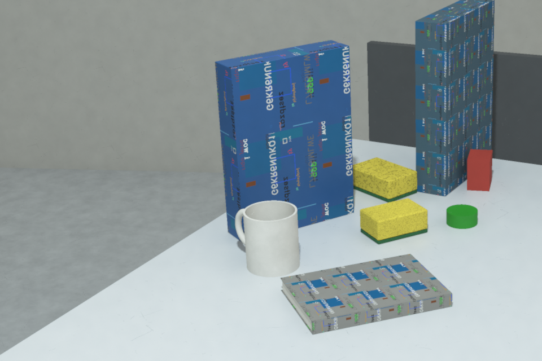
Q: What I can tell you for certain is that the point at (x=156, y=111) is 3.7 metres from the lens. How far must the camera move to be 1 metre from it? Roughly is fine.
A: 2.7 metres.
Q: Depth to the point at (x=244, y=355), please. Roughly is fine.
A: 1.1 metres.
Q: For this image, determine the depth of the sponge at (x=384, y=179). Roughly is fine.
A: 1.5 metres.
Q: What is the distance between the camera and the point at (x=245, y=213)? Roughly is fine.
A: 1.3 metres.
